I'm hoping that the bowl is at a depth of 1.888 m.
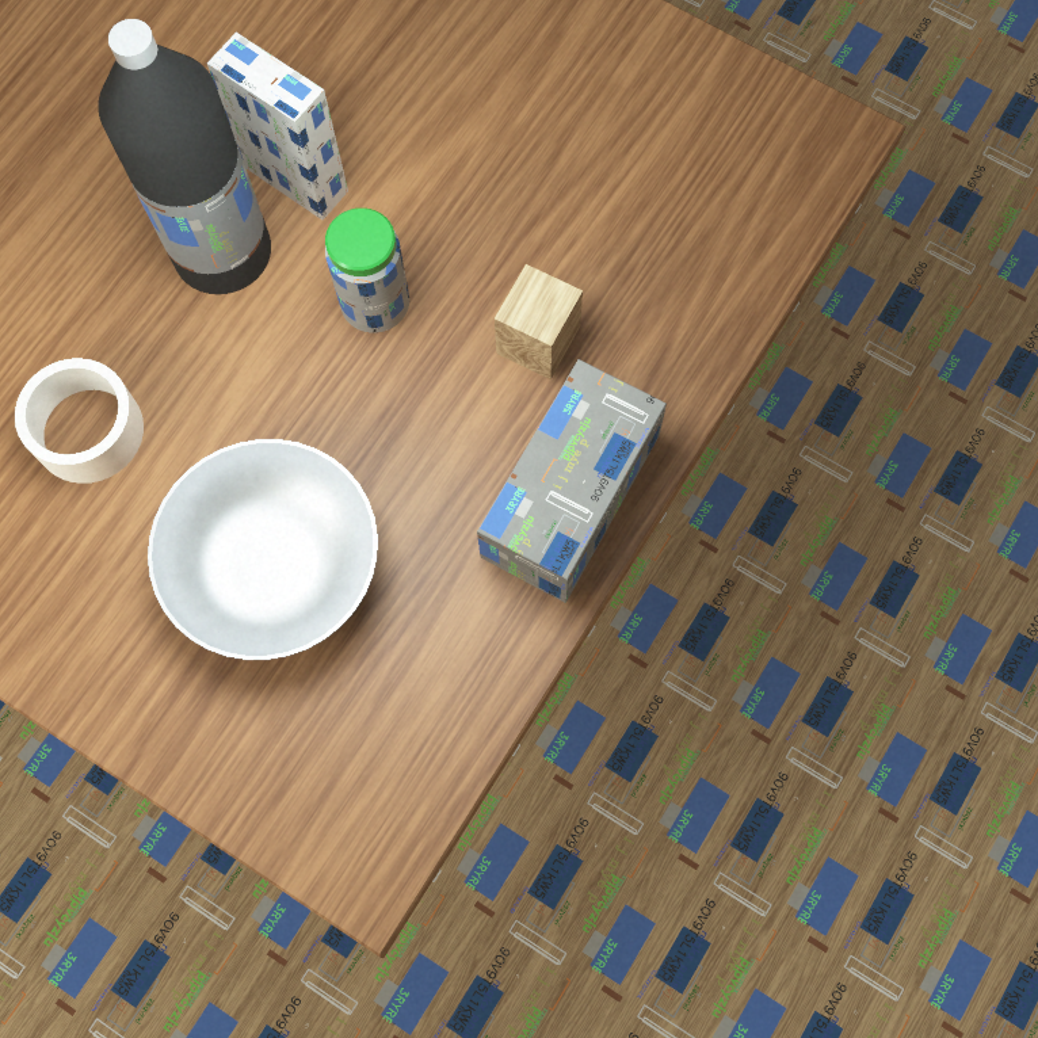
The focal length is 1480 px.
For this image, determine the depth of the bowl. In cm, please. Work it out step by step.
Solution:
Real span ≈ 18.0 cm
Edges: (154, 585), (371, 513)
Span in pixels = √((371 - 154)² + (585 - 513)²) = 229 px
Distance from the camera = focal length · real span / span in pixels = 1480 · 18.0 / 229 = 116.3 cm
